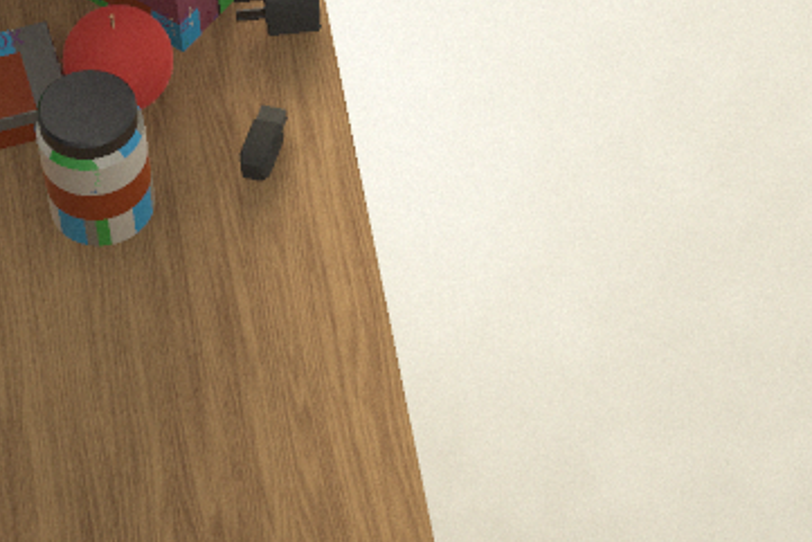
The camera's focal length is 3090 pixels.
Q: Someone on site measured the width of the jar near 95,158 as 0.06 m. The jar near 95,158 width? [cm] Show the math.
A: Actual size = 6.0 cm (from the question)
Answer: 6.0 cm
